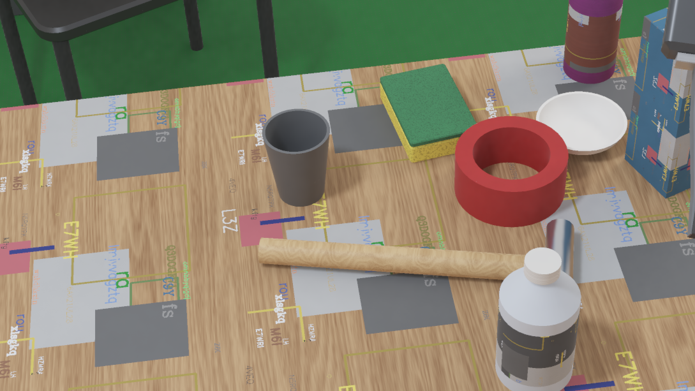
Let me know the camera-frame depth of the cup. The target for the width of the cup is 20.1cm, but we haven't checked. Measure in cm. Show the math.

Physical span ~ 5.7 cm
Opposite edges: (268, 157), (327, 157)
Span in pixels = 327 - 268 = 59 px
Focal length ~ 1370 px
Distance from the camera = focal length * physical span / span in pixels = 1370 * 5.7 / 59 = 132.4 cm
